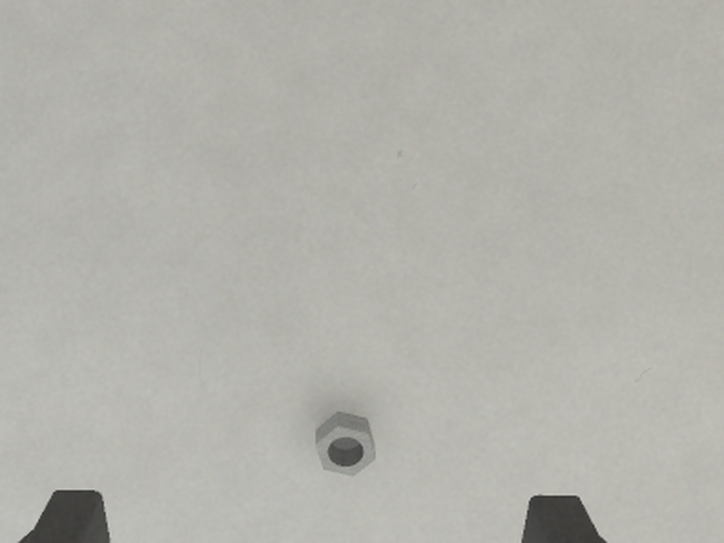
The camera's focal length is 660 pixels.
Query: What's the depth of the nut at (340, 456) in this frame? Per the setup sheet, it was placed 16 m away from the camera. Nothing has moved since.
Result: Roughly 16 centimetres. The 16 m figure must have the wrong number or unit.
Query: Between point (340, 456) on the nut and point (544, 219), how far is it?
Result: roughly 7 centimetres
